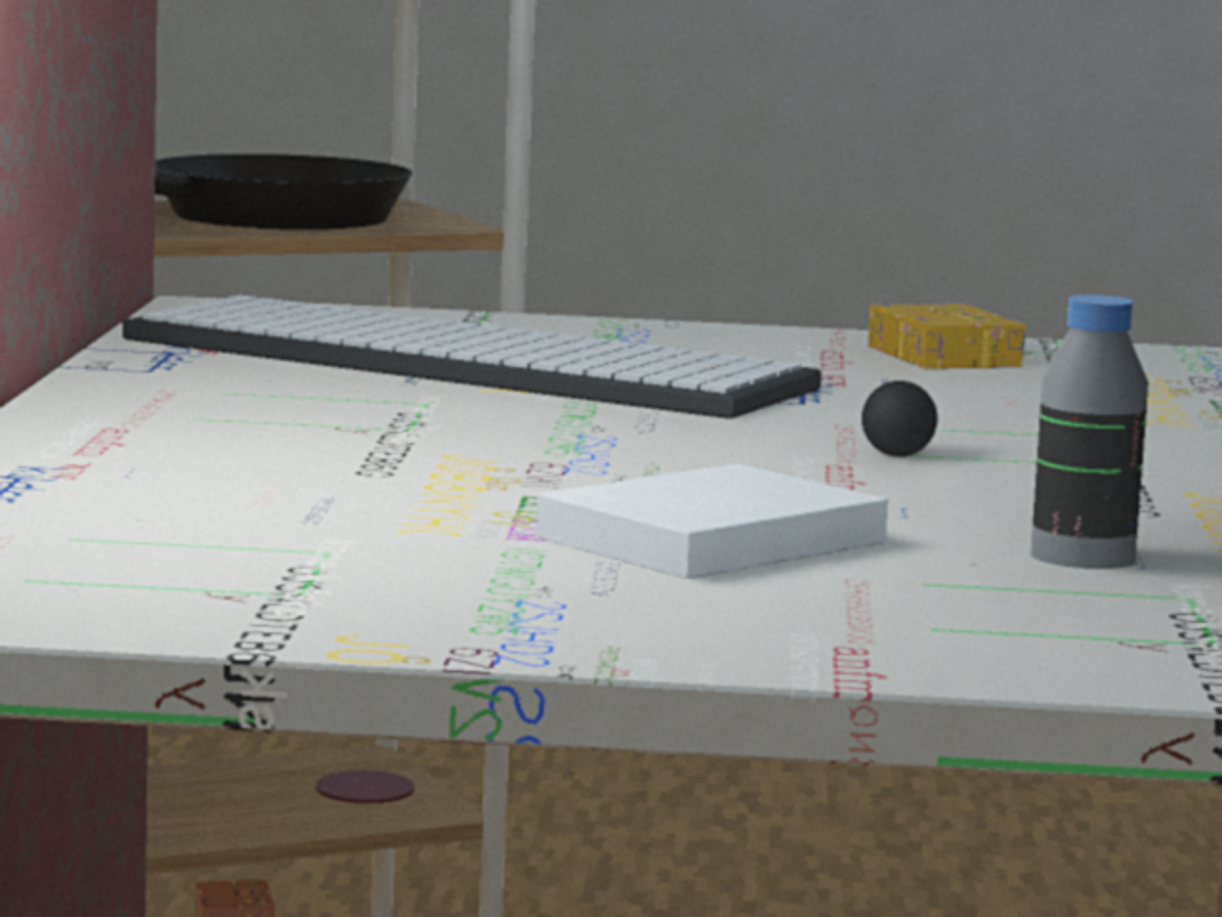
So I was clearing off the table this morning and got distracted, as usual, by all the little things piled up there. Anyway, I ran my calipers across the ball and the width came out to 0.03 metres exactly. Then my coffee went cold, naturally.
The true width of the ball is 0.03 metres.
